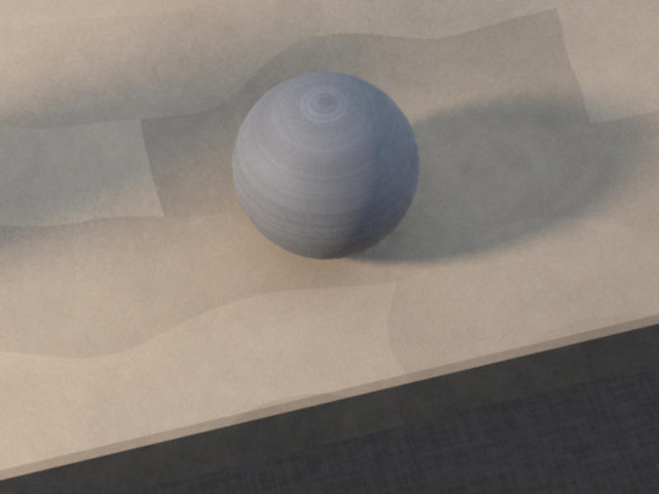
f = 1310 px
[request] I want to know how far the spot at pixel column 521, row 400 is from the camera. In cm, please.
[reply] 120.5 centimetres.
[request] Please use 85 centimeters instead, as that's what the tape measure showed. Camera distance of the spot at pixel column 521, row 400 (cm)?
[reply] 85 centimetres.
